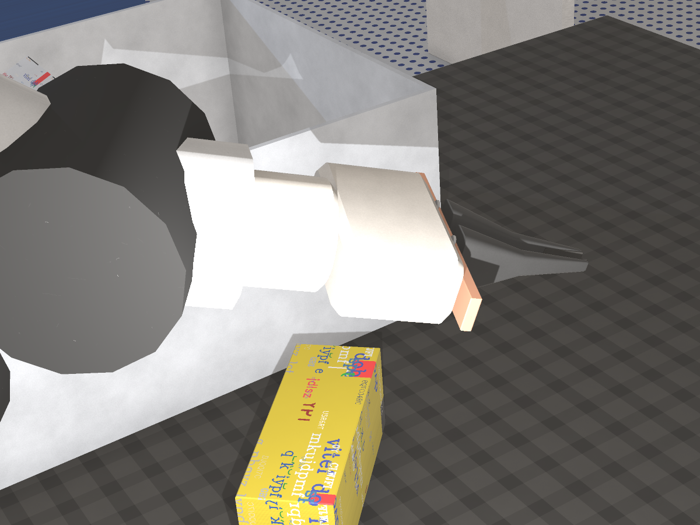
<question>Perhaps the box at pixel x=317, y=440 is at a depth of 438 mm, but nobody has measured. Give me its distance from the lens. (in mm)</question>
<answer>930</answer>
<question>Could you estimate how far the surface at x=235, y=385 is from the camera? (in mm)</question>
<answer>1121</answer>
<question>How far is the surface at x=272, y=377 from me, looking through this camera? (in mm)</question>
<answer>1136</answer>
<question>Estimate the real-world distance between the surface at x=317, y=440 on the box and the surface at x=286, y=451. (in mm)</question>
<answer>24</answer>
